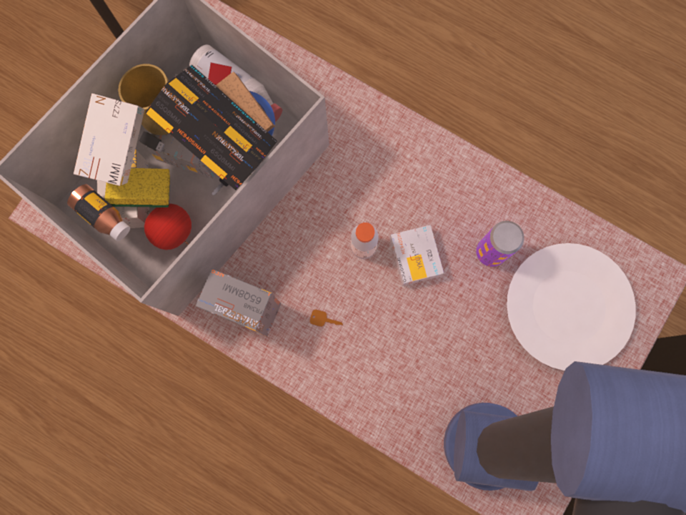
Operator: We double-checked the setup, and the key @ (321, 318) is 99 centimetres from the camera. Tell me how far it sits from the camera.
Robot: 99 centimetres
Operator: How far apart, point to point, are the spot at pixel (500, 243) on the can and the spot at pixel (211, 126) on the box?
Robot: 38.3 centimetres
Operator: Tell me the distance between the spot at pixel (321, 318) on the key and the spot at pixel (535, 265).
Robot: 30.7 centimetres
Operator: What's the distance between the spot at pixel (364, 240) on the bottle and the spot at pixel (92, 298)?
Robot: 84.7 centimetres
